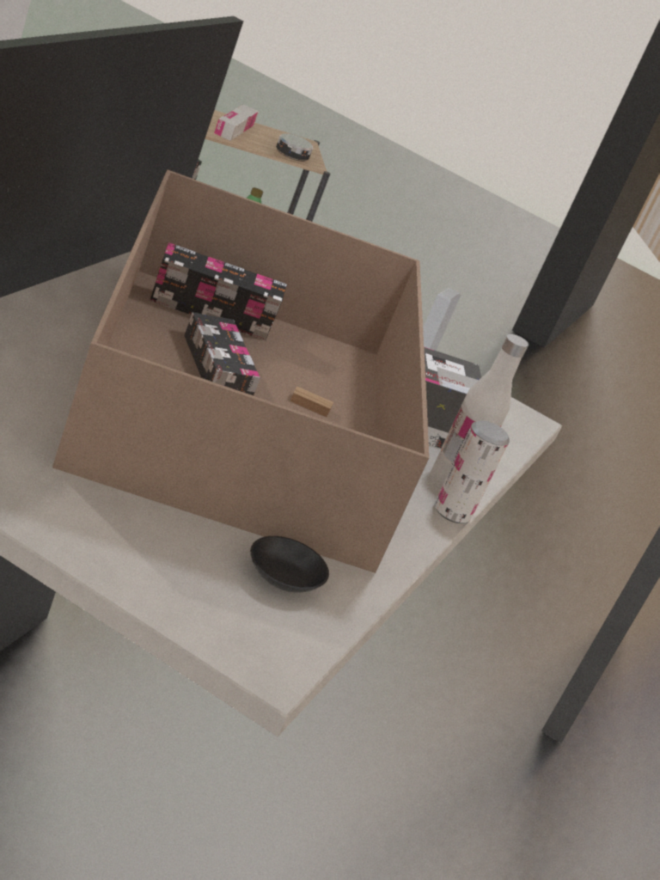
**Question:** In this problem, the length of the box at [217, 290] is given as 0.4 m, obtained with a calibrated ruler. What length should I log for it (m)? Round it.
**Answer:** 0.4 m.

